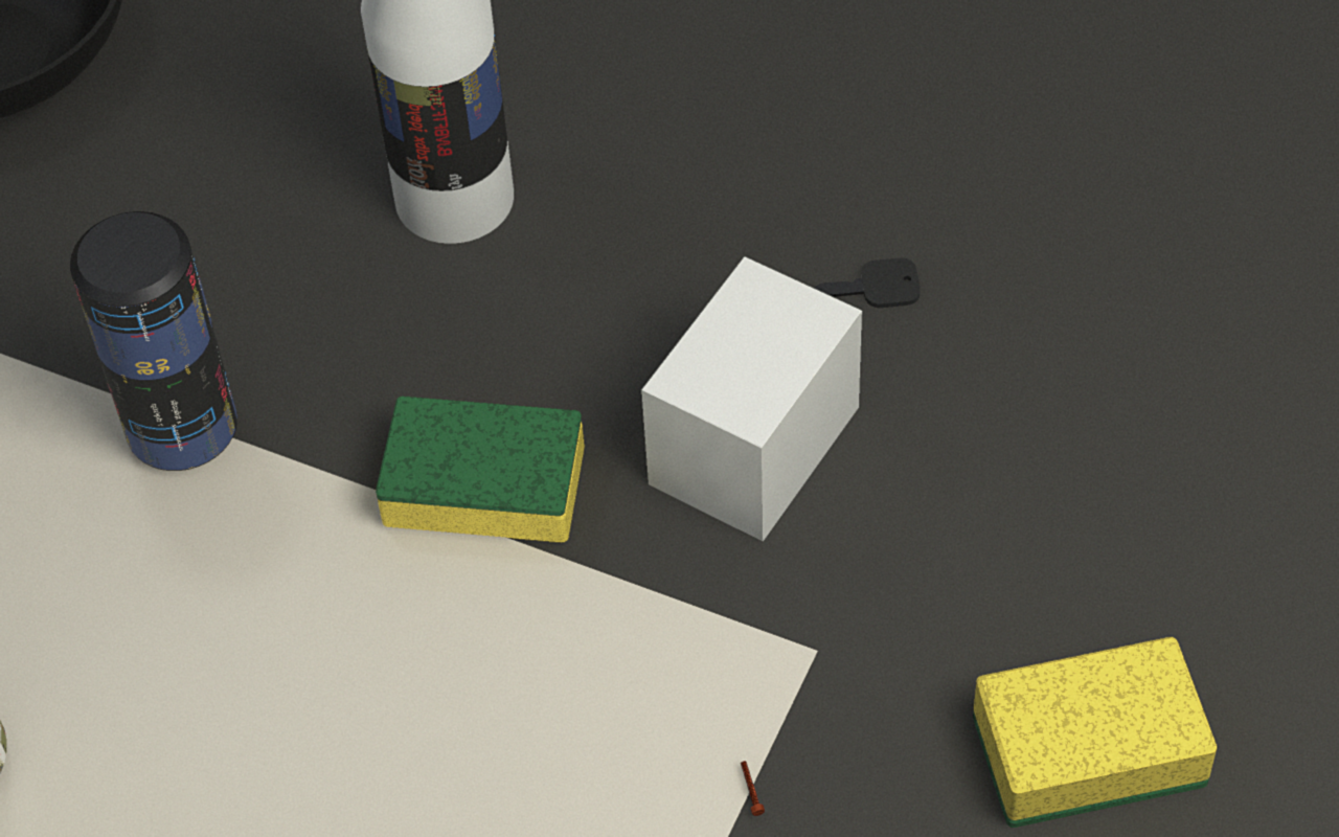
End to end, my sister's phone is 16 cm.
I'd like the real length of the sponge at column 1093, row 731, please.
9.4 cm
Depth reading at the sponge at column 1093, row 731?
117.6 cm
